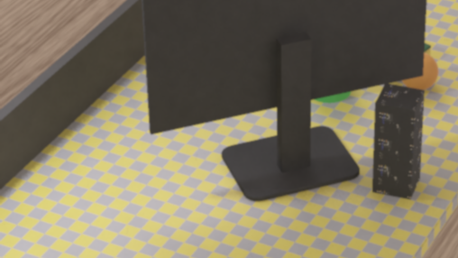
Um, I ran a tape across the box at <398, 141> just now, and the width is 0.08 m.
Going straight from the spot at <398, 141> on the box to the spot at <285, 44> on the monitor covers 0.25 m.
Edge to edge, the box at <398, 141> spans 0.08 m.
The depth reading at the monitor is 2.73 m.
